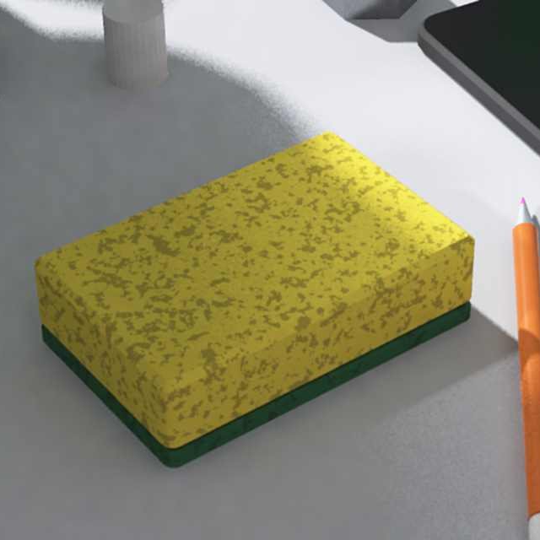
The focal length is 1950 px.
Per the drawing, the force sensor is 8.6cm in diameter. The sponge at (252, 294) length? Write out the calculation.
Depth ≈ 52.5 cm
Edge pixels: (78, 377), (427, 203)
Apparent size = √((427 - 78)² + (377 - 203)²) = 390 px
Real size = depth · apparent size / focal length = 52.5 · 390 / 1950 = 10.5 cm
